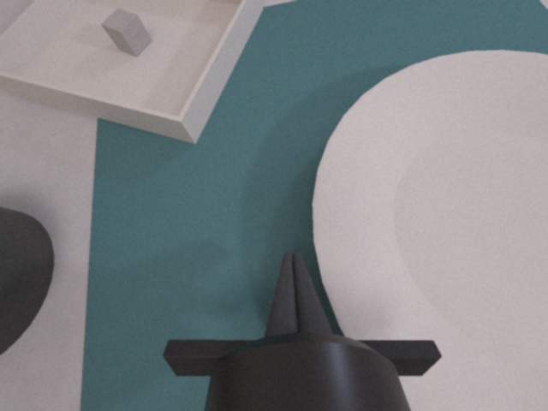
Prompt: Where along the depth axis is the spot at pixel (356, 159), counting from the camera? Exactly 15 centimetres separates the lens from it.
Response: 15 centimetres

